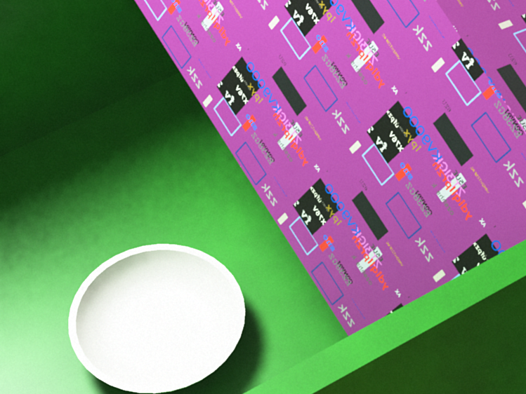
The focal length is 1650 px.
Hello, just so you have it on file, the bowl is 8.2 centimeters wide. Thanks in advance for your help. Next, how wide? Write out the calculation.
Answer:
Physical size: about 8.2 cm (your figure)
So the width is 8.2 cm.
